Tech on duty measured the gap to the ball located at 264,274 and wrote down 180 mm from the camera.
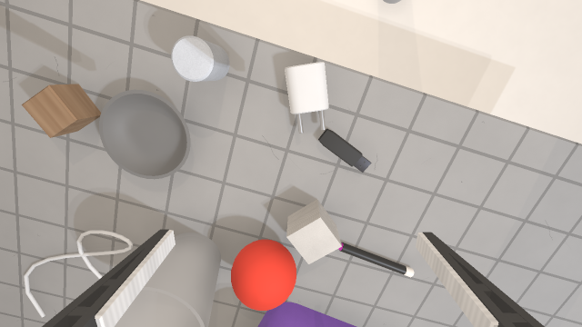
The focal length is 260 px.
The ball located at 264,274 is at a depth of 180 mm.
